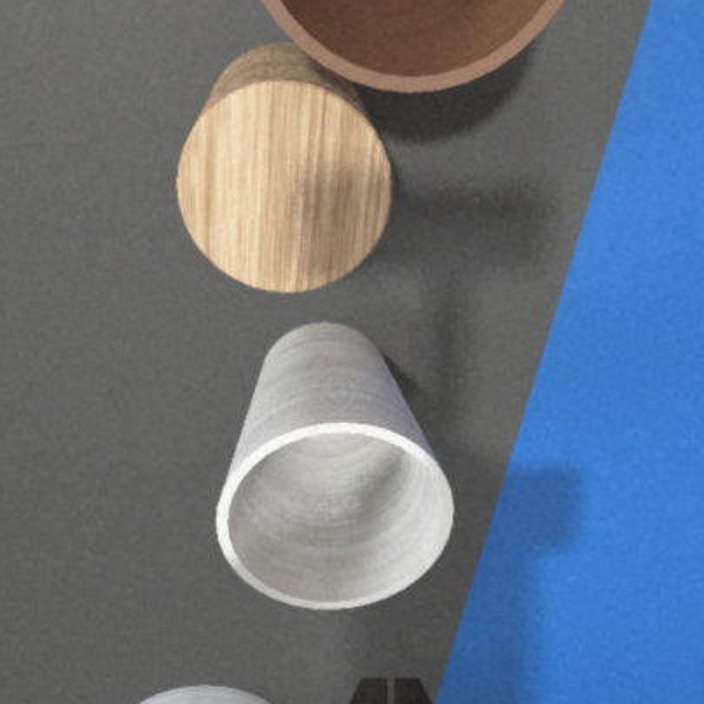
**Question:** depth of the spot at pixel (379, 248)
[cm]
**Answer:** 28

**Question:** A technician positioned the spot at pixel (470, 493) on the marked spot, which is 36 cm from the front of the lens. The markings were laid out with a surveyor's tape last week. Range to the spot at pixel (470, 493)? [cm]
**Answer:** 36

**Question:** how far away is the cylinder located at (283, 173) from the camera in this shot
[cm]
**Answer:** 19.8

